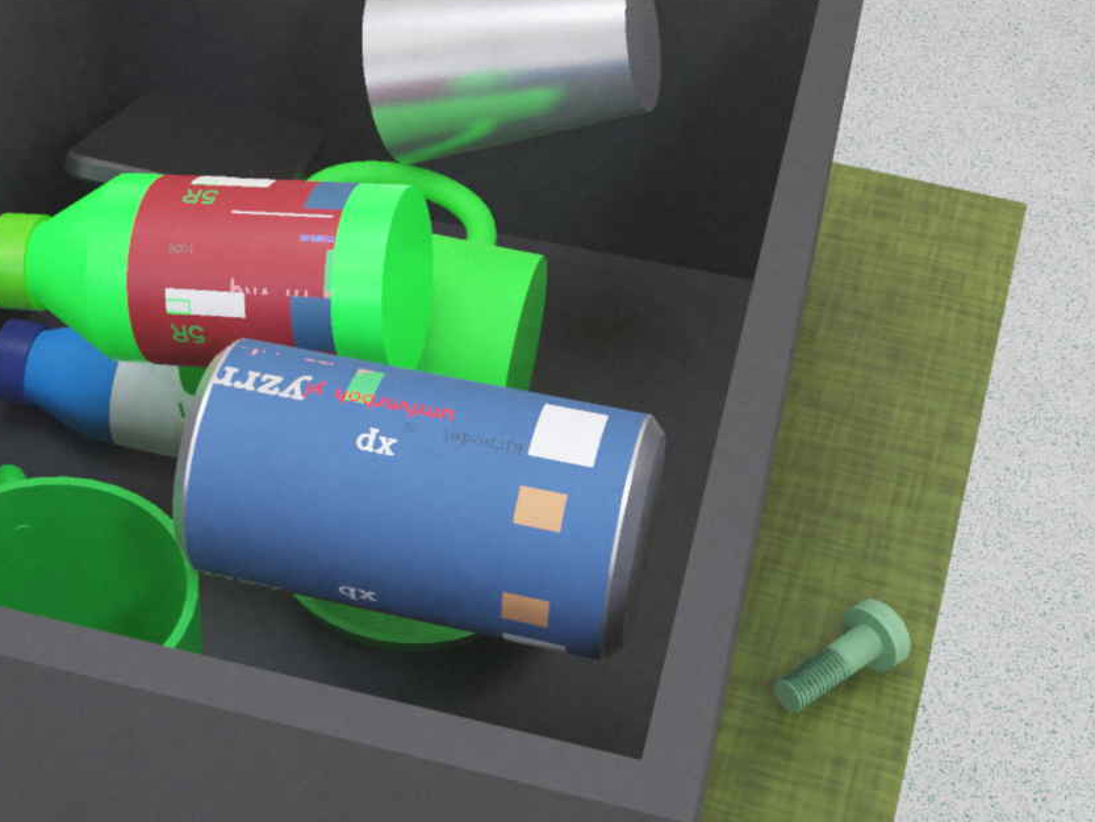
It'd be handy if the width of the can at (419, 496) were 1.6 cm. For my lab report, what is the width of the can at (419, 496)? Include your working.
Distance ~ 56.5 cm
Endpoints: (391, 614), (439, 376)
Span in pixels = sqrt((439 - 391)**2 + (614 - 376)**2) = 243 px
Focal length ~ 2140 px
Actual span = distance * span in pixels / focal length = 56.5 * 243 / 2140 = 6.4 cm
